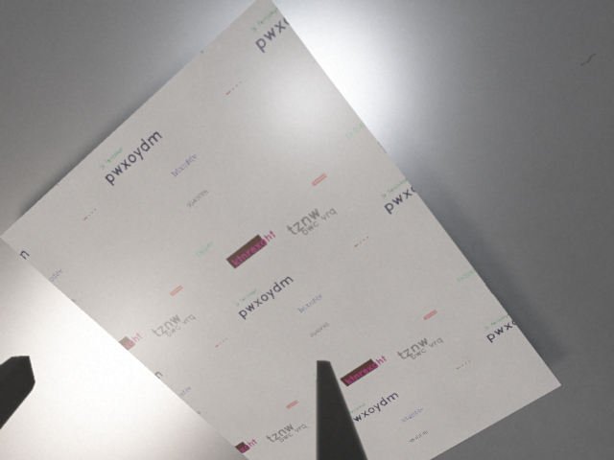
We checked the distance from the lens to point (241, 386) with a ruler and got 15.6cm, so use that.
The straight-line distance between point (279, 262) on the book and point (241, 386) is 4.7cm.
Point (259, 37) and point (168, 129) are 3.4cm apart.
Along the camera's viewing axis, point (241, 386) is 15.6cm out.
